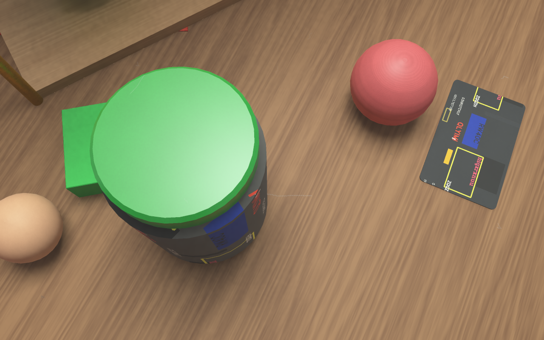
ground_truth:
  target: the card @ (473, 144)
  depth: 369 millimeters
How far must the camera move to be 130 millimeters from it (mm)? 239 millimeters.
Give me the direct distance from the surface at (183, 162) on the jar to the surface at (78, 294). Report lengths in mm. About 172 millimeters.
